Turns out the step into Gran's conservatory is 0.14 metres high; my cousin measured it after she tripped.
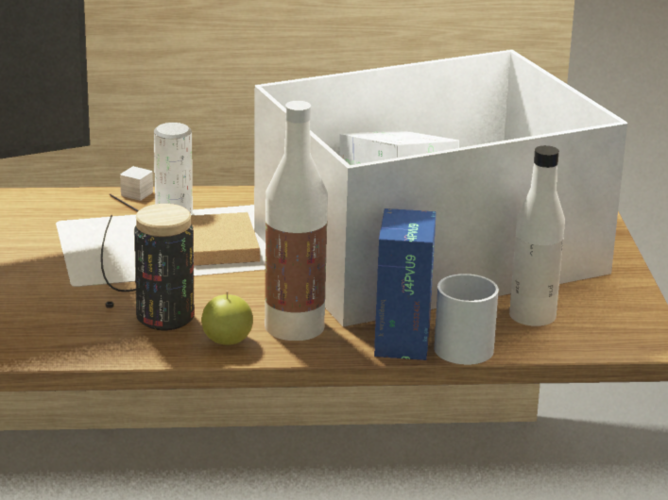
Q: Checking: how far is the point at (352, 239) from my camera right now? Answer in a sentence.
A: It's roughly 2.12 metres from the lens.
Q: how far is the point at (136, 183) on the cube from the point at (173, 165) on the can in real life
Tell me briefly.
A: About 0.12 metres, straight-line.
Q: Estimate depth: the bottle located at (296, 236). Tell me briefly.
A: Maybe 2.07 metres.
